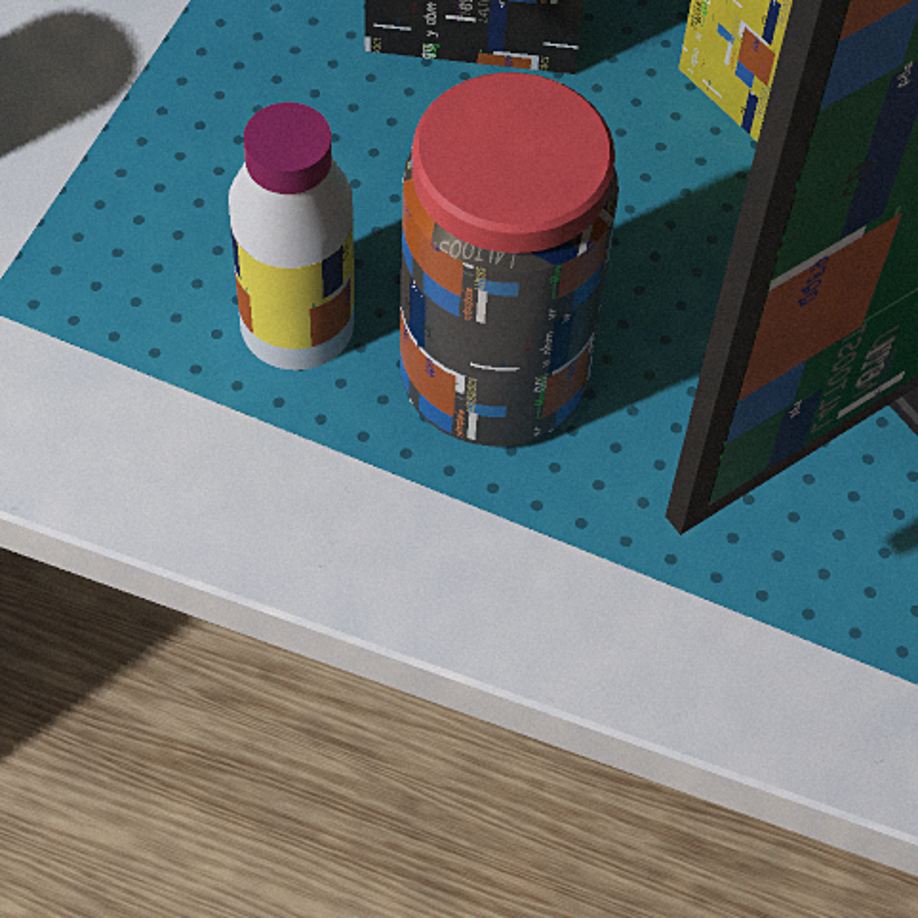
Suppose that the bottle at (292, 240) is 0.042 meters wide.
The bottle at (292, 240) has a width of 0.042 meters.
